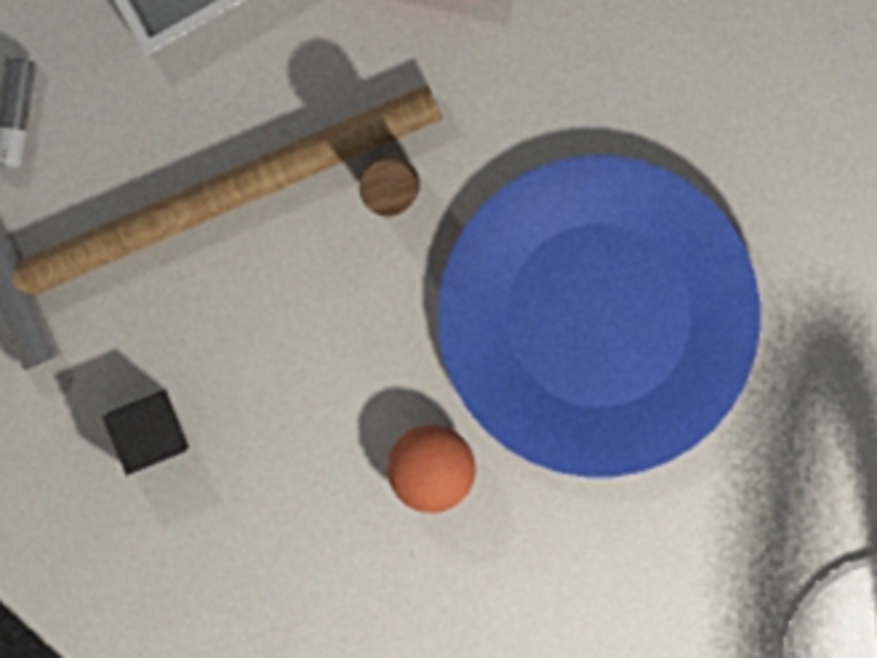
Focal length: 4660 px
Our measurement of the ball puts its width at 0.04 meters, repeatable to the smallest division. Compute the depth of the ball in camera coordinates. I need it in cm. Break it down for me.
True span = 4.0 cm, as given
Endpoints: (387, 468), (473, 468)
Span in pixels = 473 - 387 = 86 px
Depth = focal length · true span / span in pixels = 4660 · 4.0 / 86 = 216.7 cm
